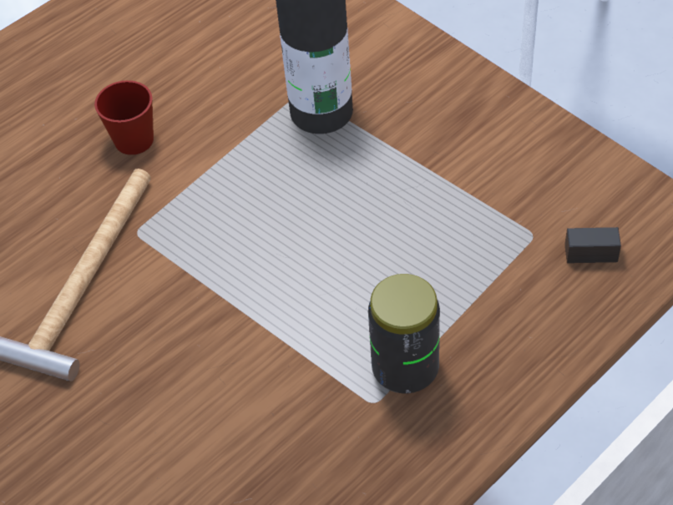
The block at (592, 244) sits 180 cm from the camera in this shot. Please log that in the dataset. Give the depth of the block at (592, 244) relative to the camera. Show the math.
Distance from the camera = 180.0 cm (from the question)
Answer: 180.0 cm
